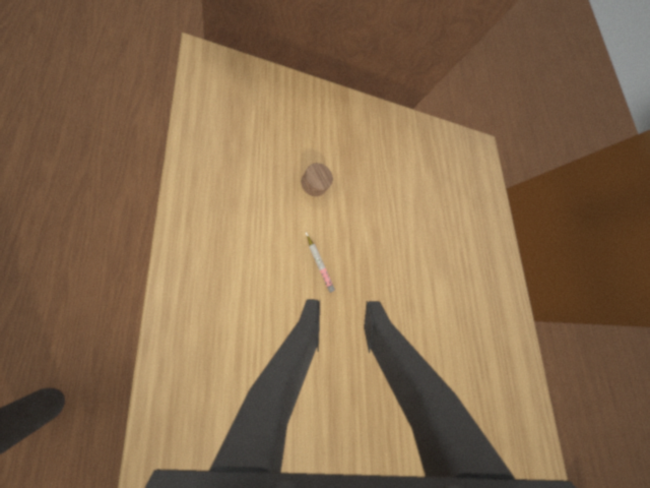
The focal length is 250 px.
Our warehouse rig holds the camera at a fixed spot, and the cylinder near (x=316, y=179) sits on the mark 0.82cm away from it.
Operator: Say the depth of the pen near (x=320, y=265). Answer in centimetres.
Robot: Roughly 34.8cm.
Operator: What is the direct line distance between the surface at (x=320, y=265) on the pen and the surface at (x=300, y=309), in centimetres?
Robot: Roughly 6.6cm in a straight line.
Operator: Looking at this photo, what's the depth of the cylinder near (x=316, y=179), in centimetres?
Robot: 0.82cm can't be right. It looks like about 35.6cm.
